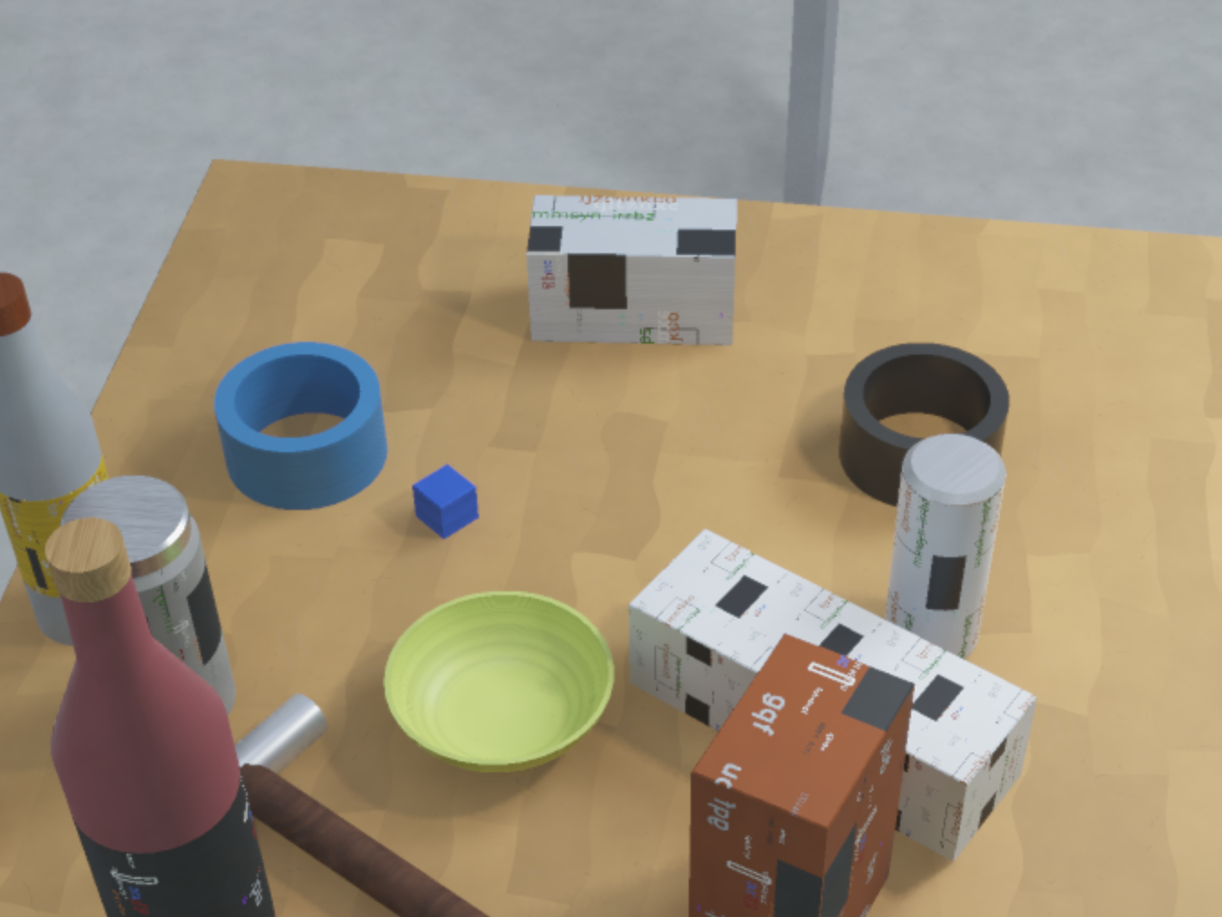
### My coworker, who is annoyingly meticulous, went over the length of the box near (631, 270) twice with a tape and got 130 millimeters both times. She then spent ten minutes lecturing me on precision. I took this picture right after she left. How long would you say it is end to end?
The answer is 130 millimeters.

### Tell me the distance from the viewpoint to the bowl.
The camera is 1149 millimeters from the bowl.

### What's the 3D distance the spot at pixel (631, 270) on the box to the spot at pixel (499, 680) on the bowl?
307 millimeters

